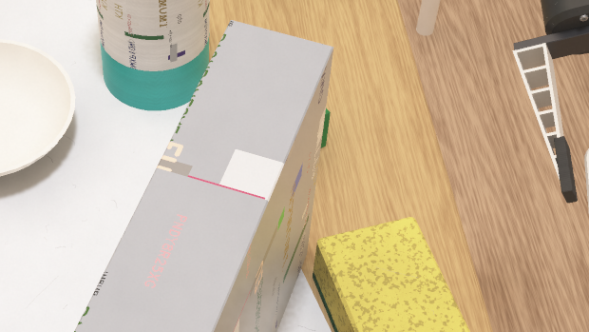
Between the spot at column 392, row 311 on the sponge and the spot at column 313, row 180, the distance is 3.5 inches.
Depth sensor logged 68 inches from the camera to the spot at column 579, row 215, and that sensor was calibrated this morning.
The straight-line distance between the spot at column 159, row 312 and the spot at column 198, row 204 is 2.4 inches.
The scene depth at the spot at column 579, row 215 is 68 inches.
